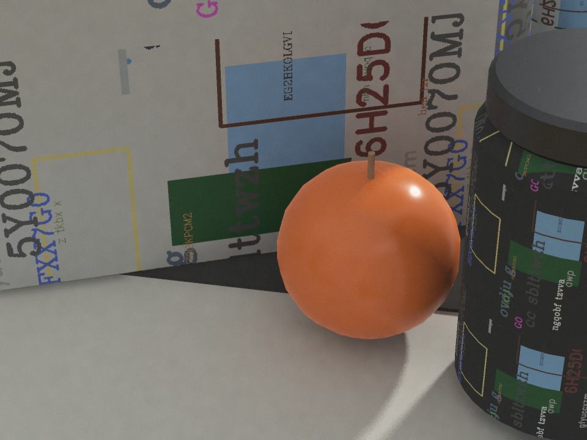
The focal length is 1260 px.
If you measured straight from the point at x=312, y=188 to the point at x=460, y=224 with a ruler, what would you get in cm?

It's about 10.2 cm.

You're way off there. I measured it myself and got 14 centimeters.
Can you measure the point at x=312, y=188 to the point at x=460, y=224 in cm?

It's 14 cm, as stated.

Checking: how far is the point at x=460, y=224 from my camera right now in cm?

73.1 cm.

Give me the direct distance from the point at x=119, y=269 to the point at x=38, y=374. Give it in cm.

It comes to 8.7 cm.

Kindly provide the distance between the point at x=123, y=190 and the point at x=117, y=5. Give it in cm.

It comes to 10.5 cm.

